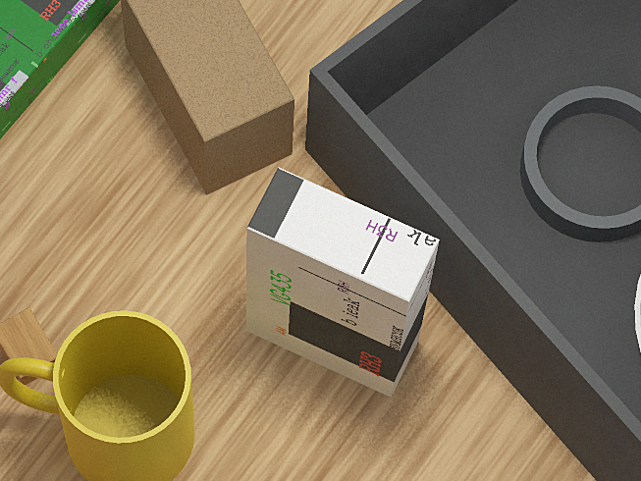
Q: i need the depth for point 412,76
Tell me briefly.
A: Estimated at 1.59 m.
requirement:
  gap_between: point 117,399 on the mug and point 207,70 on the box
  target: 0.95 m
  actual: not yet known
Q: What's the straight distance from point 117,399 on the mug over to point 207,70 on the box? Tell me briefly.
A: About 0.2 m apart.
